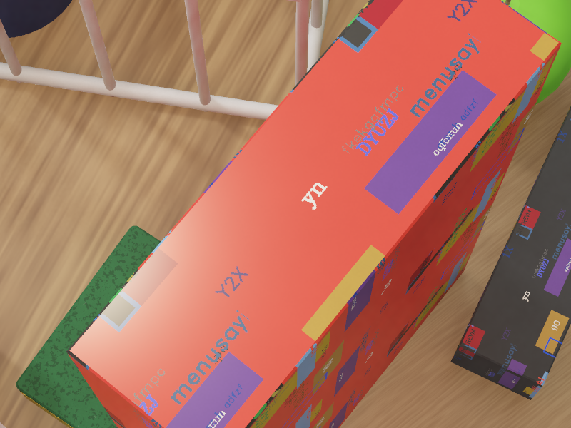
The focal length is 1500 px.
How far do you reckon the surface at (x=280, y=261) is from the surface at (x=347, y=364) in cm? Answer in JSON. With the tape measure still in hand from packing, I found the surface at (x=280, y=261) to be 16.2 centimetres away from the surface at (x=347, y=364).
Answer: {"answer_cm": 16.2}
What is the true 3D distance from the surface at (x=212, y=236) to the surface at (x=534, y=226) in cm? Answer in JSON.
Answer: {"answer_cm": 39.5}
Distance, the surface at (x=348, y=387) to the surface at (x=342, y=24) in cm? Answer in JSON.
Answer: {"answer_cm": 31.7}
